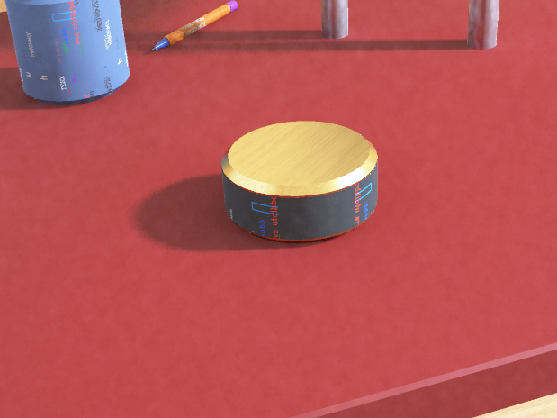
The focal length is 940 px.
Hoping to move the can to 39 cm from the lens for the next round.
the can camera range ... 48.3 cm.
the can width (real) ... 8.2 cm.
